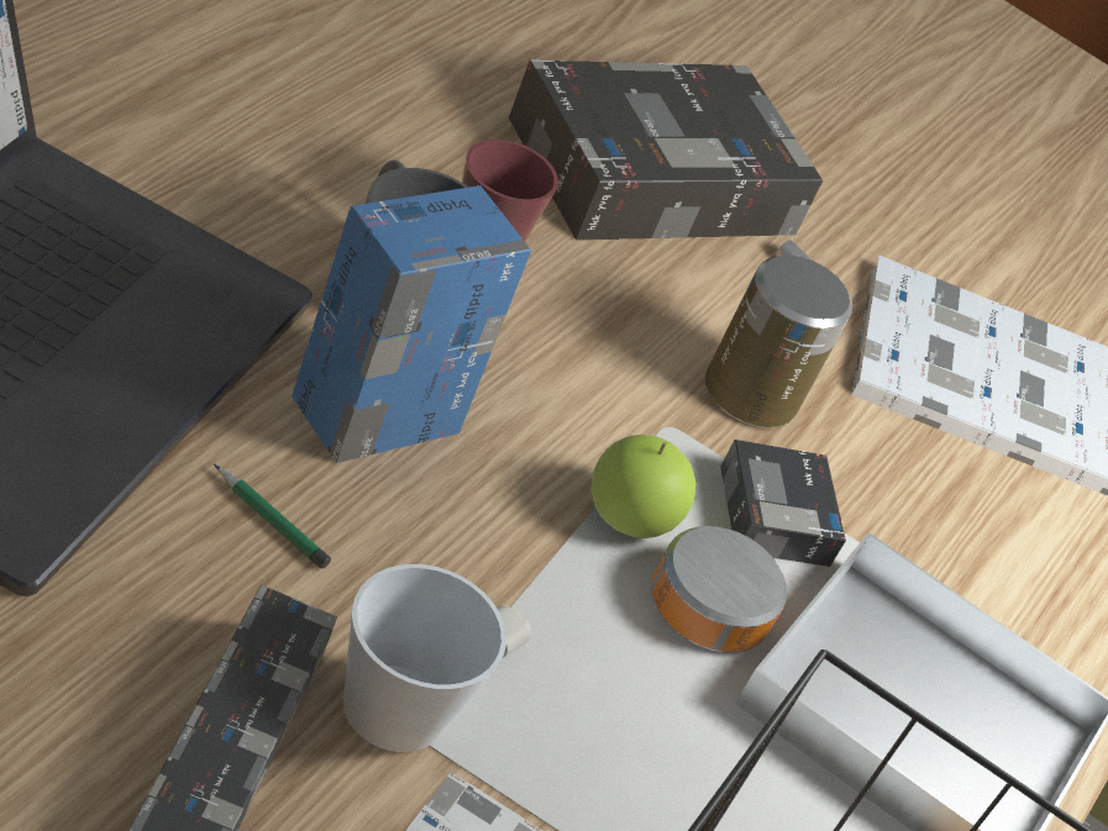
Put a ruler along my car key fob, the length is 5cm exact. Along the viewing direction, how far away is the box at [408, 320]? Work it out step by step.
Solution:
True span ≈ 18.3 cm
Endpoints: (371, 453), (452, 190)
Span in the image = √((452 - 371)² + (453 - 190)²) = 275 px
Focal length ≈ 2060 px
Depth = focal length × true span / span in the image = 2060 × 18.3 / 275 = 137.1 cm
